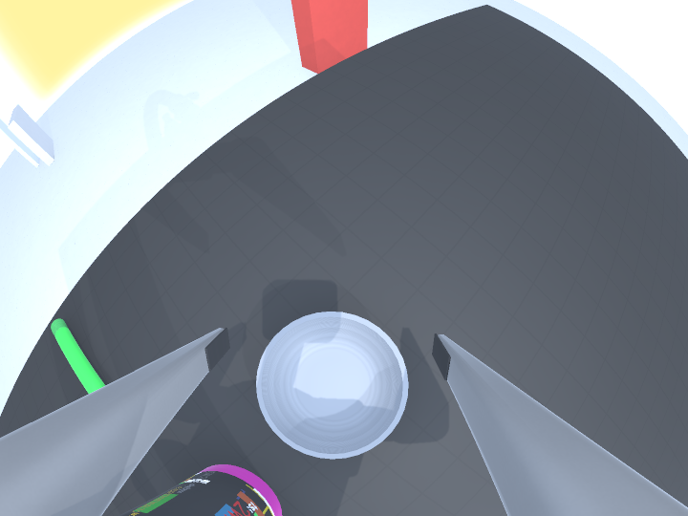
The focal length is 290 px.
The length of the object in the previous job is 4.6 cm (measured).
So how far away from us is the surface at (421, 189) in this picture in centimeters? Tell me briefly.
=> Maybe 20.4 cm.
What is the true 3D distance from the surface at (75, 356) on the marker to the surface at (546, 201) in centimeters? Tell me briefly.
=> It's about 40.2 cm.
